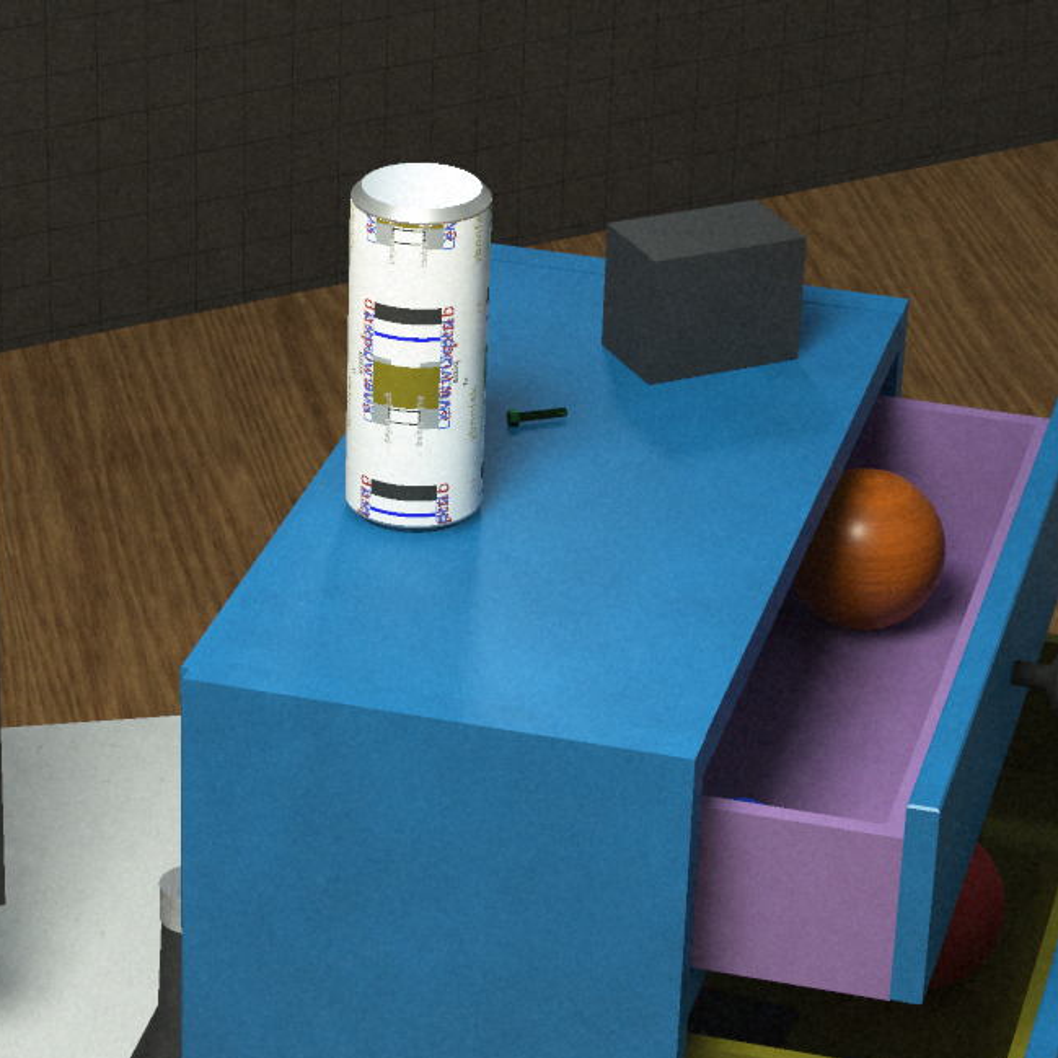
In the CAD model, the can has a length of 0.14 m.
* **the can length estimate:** 0.14 m.
